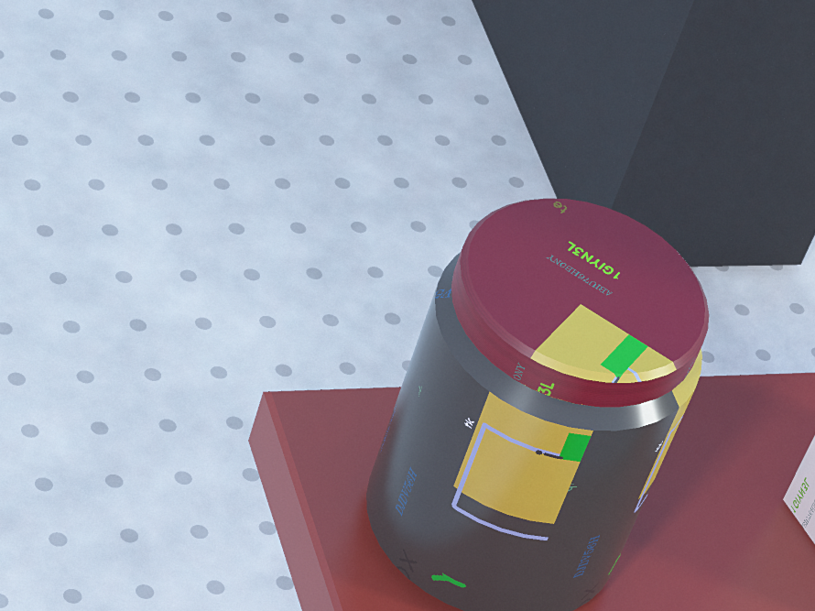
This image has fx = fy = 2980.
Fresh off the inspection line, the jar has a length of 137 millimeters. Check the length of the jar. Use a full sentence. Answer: The span of the jar along its longest direction is 137 millimeters.
